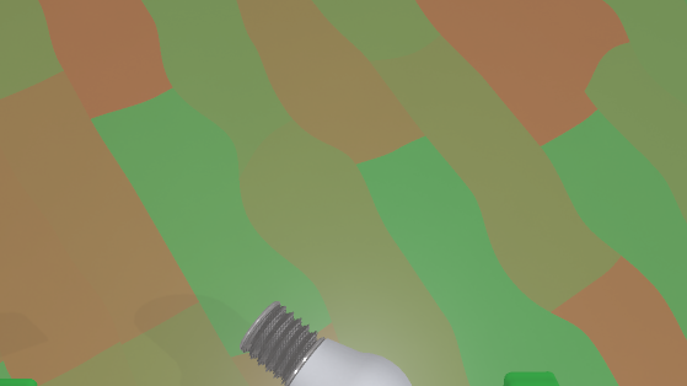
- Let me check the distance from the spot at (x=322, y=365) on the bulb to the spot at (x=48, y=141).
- 11.6 centimetres.
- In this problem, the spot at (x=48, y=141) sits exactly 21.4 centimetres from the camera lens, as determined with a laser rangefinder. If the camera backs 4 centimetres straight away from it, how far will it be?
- 25.4 centimetres.
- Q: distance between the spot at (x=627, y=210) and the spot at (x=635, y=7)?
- 7.6 centimetres.
